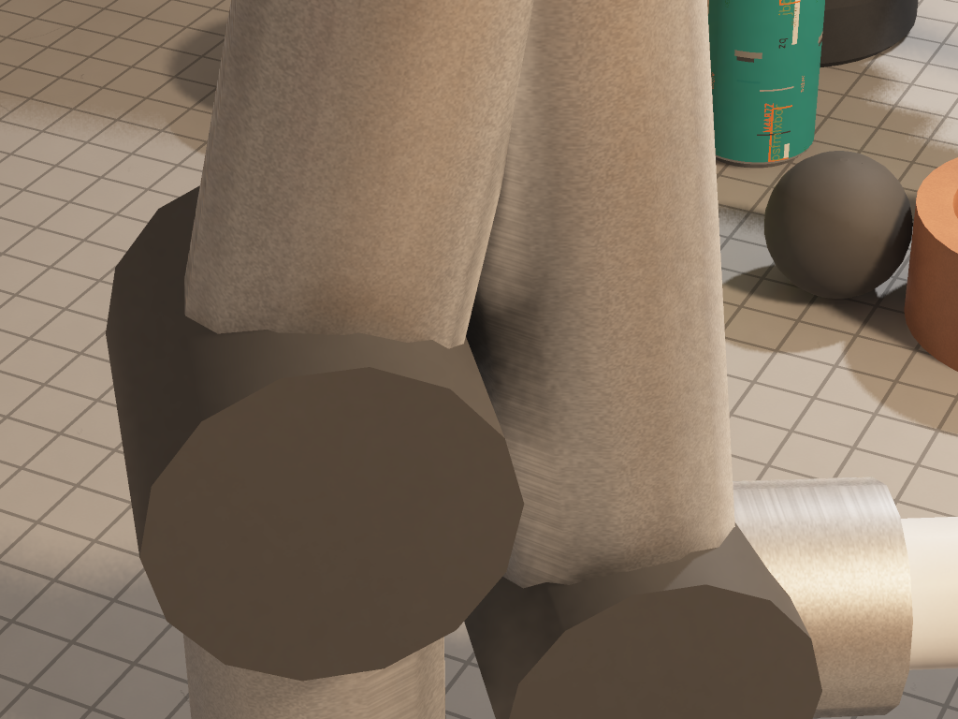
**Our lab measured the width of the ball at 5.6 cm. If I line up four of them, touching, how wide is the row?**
That would be 22.4 cm.

